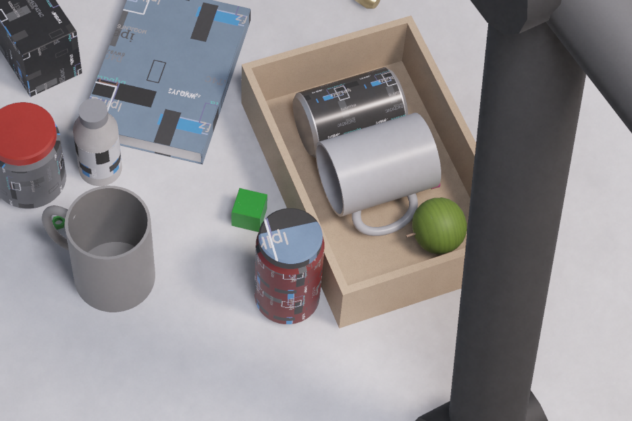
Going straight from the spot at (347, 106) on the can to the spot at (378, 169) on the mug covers 0.3 ft.
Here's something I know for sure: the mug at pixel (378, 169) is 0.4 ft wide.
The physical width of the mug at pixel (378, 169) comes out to 0.4 ft.
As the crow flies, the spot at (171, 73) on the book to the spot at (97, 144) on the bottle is 0.5 ft.
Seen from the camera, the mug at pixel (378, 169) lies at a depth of 5.3 ft.
